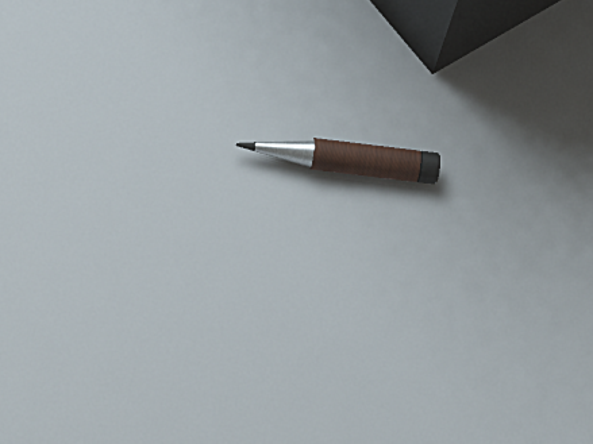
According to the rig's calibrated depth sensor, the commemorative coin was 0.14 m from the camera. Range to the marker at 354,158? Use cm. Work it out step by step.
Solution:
Physical size ≈ 1.6 cm
Edges: (336, 172), (340, 140)
Size in pixels = √((340 − 336)² + (172 − 140)²) = 32 px
Focal length ≈ 2550 px
Depth = focal length × physical size / size in pixels = 2550 × 1.6 / 32 = 127.5 cm
